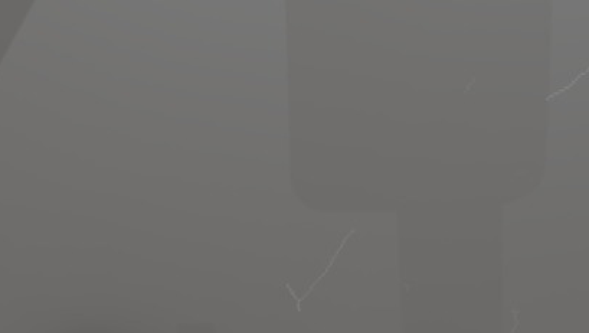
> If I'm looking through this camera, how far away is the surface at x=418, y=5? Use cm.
21.5
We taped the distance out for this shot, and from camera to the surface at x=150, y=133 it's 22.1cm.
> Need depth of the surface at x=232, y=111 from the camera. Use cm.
22
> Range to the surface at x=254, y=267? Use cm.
23.4
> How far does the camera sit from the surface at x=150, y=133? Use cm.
22.1
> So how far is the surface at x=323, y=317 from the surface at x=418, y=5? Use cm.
7.3
